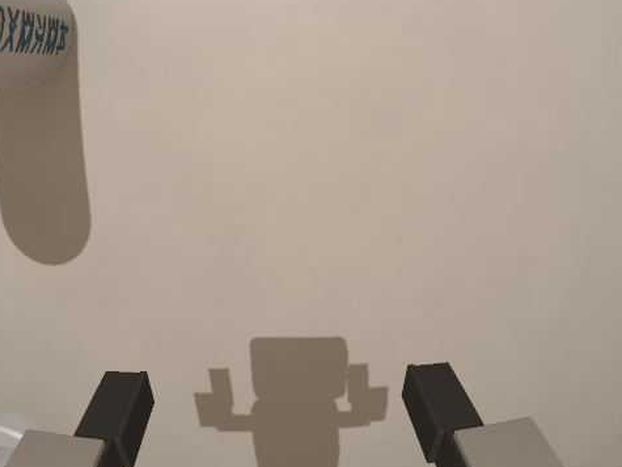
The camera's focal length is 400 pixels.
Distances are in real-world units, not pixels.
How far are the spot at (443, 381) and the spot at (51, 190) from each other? 0.196m
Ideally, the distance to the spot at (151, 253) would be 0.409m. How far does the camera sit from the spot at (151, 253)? 0.195m
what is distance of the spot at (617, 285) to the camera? 0.236m
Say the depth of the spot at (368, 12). 0.165m
